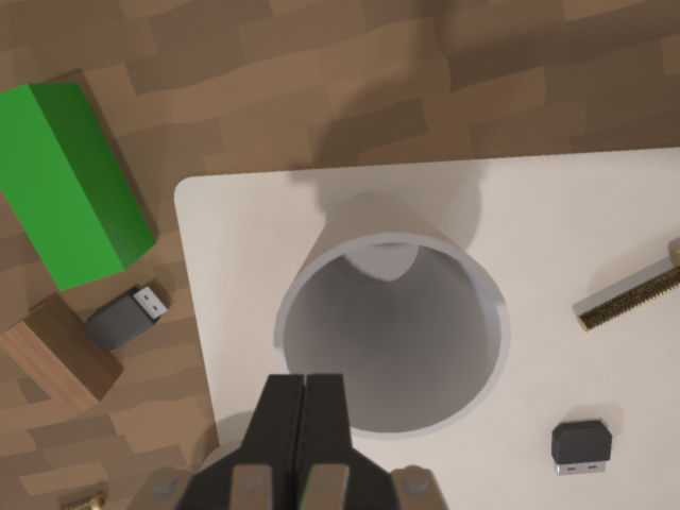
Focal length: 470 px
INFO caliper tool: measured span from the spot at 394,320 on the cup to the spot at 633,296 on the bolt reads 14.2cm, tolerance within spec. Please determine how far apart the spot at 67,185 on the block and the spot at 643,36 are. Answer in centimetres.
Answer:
29.6 centimeters.
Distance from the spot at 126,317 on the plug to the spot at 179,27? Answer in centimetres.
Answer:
16.7 centimeters.
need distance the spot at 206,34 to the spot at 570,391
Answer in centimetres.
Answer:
30.8 centimeters.
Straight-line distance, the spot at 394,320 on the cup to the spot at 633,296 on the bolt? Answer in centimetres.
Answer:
14.2 centimeters.
